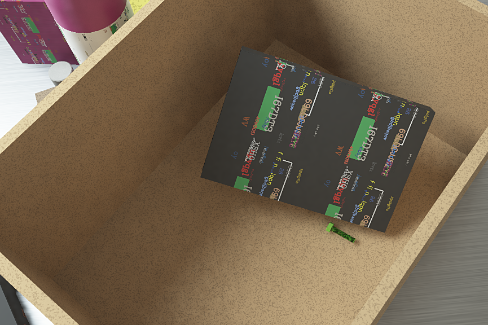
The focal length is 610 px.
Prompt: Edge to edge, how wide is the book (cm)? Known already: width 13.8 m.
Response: Roughly 13.8 cm. The 13.8 m figure must have the wrong number or unit.

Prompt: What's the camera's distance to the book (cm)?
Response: 60.3 cm

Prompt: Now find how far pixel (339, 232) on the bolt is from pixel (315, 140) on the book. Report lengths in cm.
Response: 10.9 cm

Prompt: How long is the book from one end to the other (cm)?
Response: 19.8 cm

